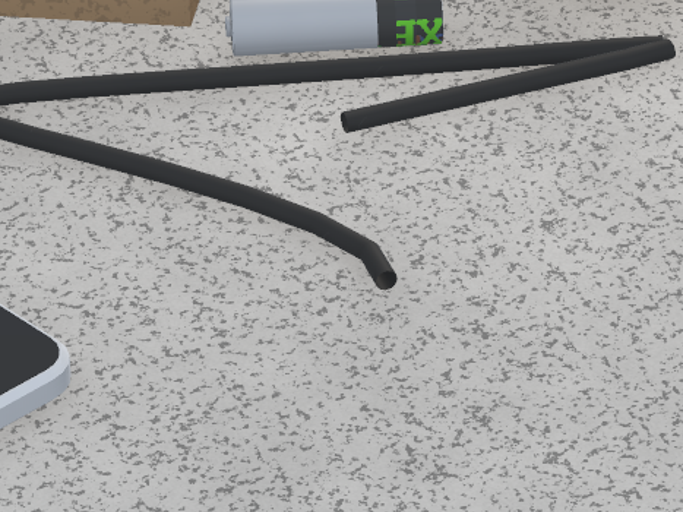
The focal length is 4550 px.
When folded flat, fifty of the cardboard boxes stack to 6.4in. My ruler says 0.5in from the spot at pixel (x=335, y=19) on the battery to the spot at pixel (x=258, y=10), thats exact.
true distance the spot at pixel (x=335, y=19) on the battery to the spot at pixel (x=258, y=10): 0.5in
